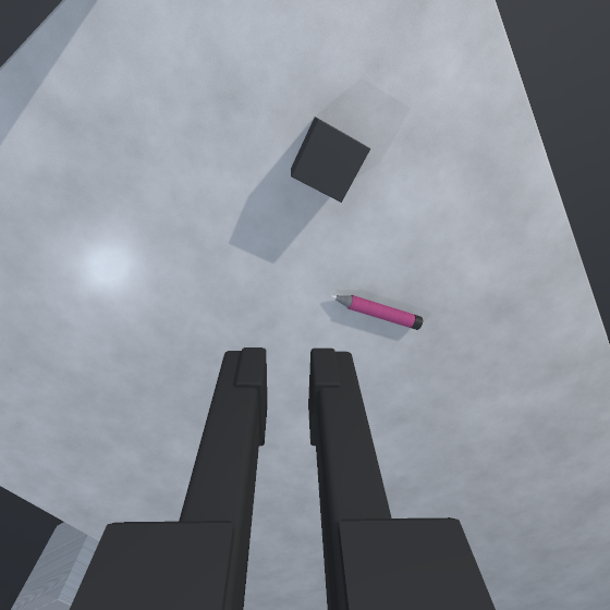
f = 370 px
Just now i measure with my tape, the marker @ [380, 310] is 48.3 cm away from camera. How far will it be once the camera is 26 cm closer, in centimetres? 22.3 cm
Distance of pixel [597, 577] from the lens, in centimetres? 88.3 cm
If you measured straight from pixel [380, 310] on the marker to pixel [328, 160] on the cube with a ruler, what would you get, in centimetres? 20.9 cm
